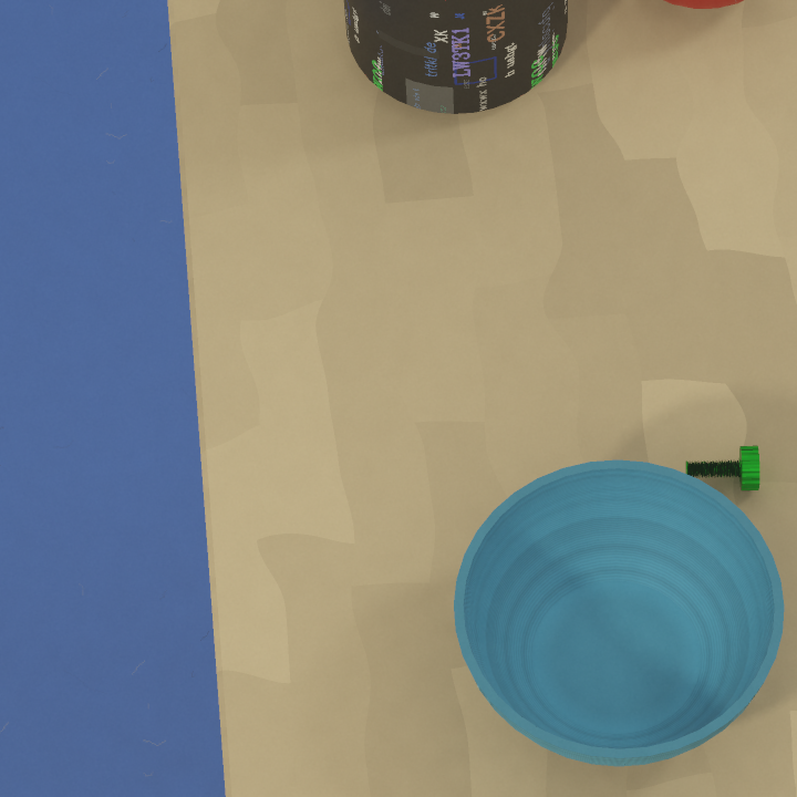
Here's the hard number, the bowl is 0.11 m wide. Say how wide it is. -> 0.11 m
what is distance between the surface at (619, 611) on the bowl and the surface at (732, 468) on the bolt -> 0.067 m
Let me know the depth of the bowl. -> 1.203 m
